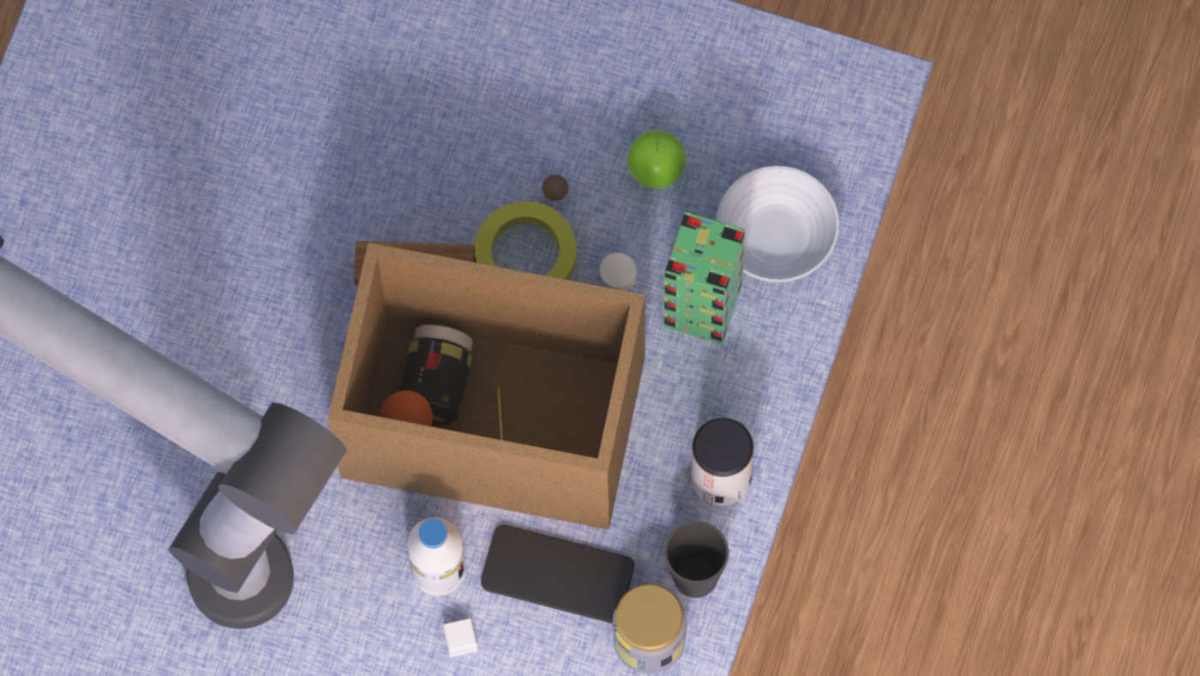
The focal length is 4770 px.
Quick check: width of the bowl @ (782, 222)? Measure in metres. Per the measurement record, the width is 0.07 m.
0.07 m.

